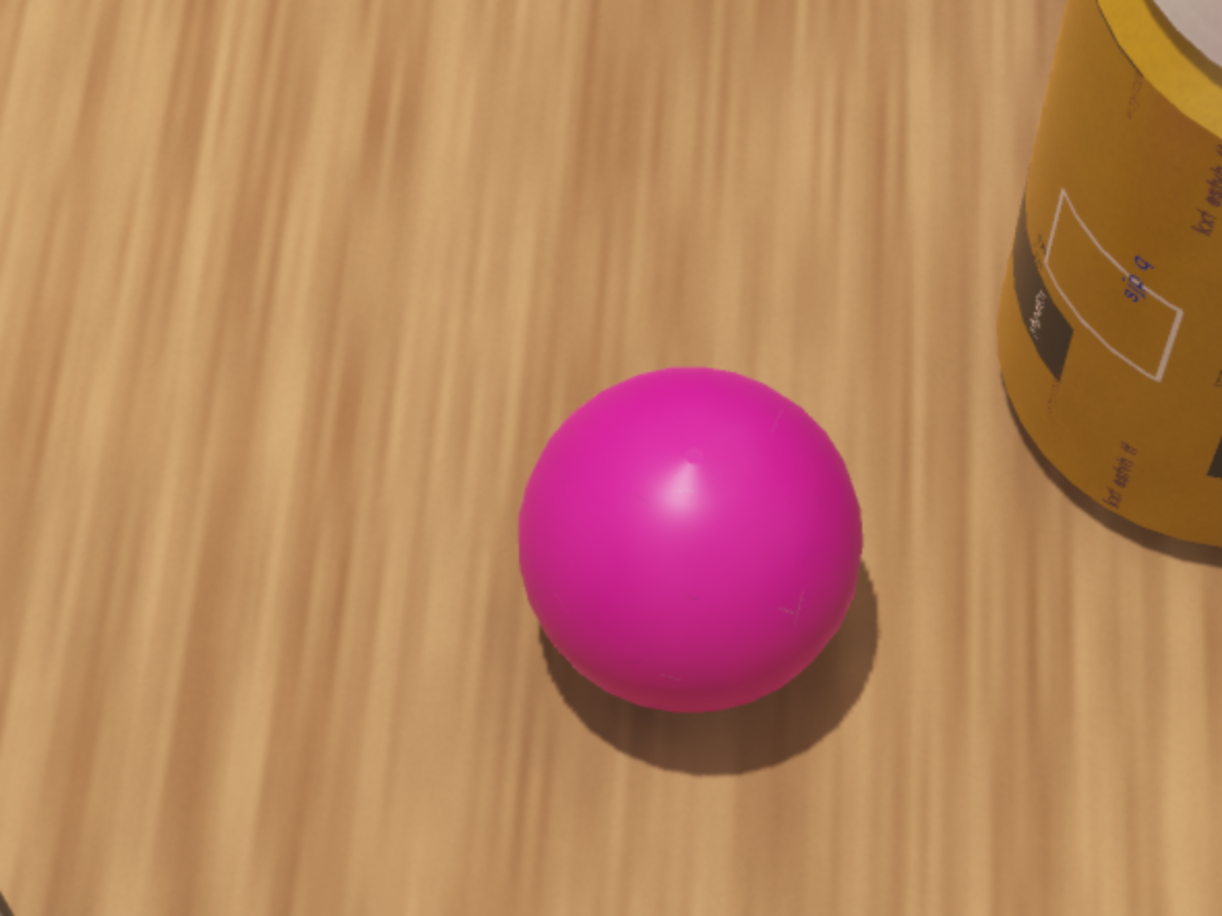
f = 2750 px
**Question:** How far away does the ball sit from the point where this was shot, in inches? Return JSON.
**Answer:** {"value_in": 12.6}

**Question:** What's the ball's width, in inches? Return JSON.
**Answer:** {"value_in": 1.6}

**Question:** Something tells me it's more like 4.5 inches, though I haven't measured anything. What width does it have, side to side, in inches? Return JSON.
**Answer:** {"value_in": 1.6}

